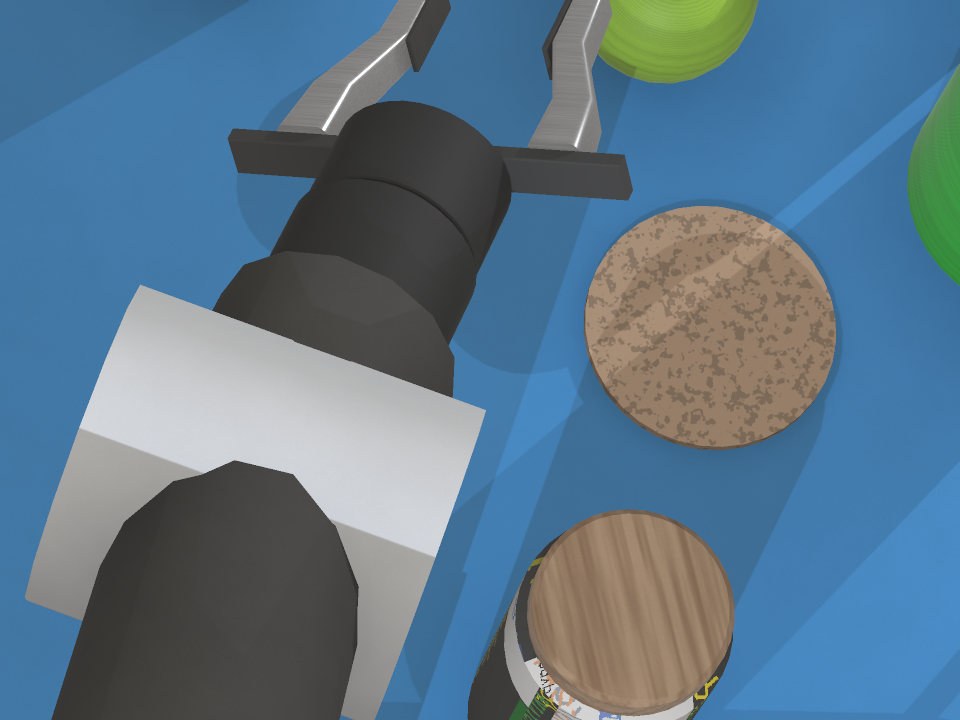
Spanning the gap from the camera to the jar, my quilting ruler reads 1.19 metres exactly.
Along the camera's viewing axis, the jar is 1.19 metres out.
